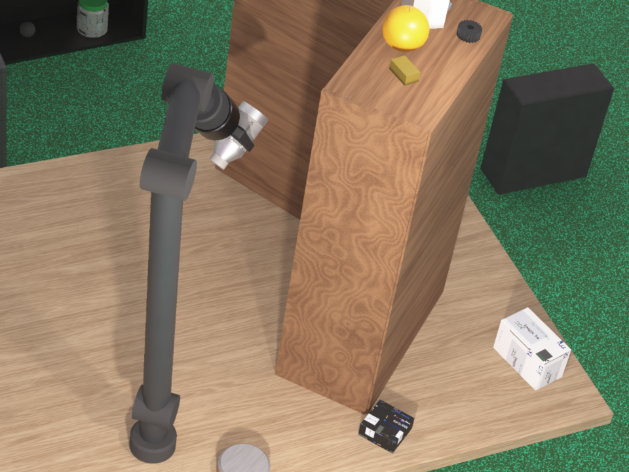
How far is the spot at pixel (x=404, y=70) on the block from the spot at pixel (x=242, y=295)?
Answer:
0.69 metres
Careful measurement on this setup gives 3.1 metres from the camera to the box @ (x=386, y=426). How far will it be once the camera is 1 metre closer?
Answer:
2.1 metres
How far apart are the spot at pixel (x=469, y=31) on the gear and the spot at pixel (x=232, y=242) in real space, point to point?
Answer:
0.8 metres
